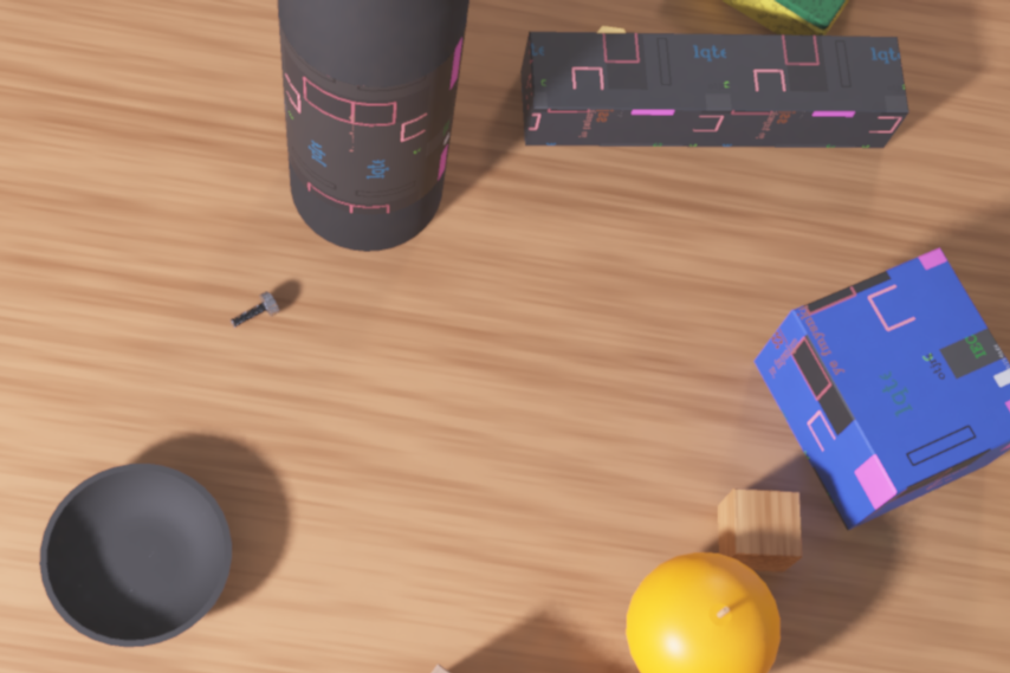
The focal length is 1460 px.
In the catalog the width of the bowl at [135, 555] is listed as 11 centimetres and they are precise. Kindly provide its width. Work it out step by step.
Physical size = 11.0 cm (as stated)
There's nothing to calculate: the width is 11.0 cm.
